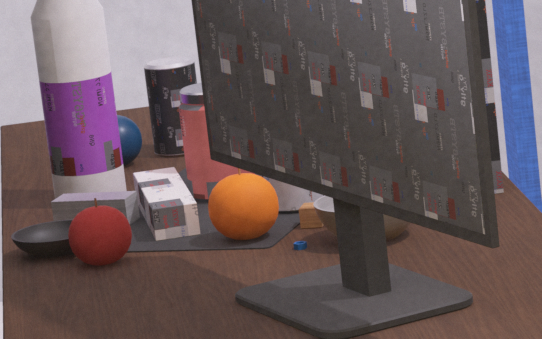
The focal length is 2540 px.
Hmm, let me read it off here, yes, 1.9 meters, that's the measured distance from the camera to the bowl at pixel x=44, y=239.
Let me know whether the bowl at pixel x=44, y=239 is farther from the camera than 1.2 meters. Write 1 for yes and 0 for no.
1

